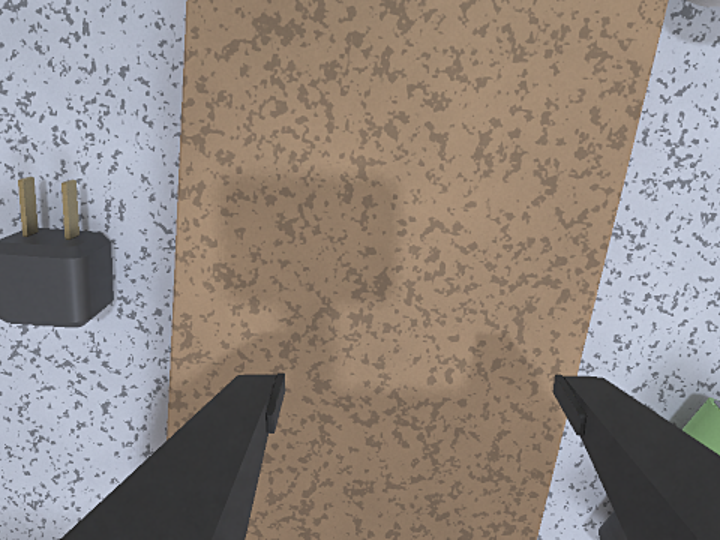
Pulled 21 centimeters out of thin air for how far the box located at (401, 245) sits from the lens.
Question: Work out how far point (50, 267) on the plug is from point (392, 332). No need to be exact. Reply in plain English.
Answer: Close to 10 centimeters.

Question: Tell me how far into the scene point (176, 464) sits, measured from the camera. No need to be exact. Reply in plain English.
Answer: About 9 centimeters from the camera.

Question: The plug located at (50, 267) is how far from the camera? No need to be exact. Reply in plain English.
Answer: Roughly 18 centimeters.

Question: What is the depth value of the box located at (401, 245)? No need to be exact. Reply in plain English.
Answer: Close to 18 centimeters.

